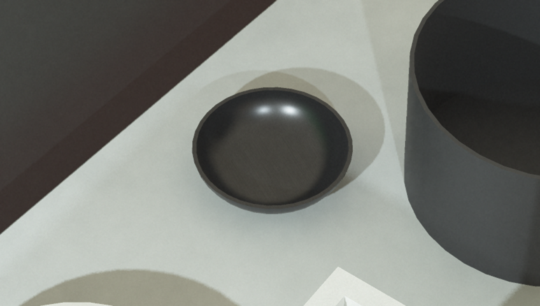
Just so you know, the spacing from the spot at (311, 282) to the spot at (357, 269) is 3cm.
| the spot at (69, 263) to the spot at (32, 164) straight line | 13cm |
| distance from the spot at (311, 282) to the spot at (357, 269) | 3cm |
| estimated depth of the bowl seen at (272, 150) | 106cm |
